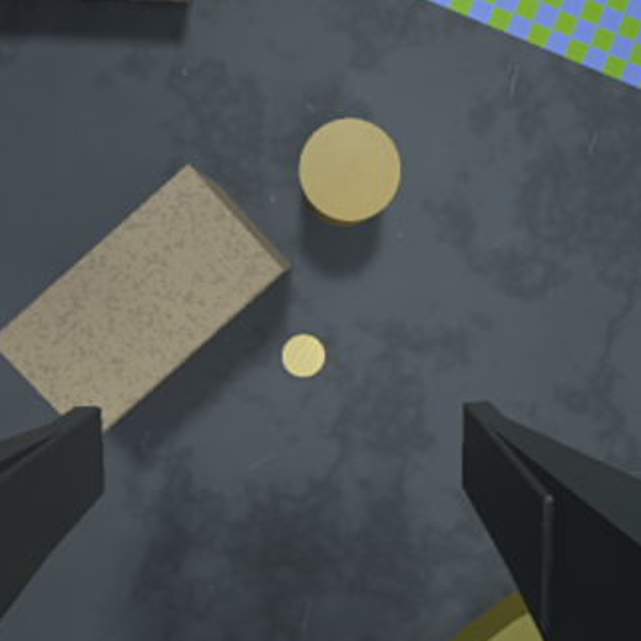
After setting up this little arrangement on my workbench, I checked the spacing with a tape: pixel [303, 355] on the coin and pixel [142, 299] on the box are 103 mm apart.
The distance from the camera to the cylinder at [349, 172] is 194 mm.
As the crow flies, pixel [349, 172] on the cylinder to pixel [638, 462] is 261 mm.
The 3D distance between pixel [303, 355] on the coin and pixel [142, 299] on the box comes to 103 mm.
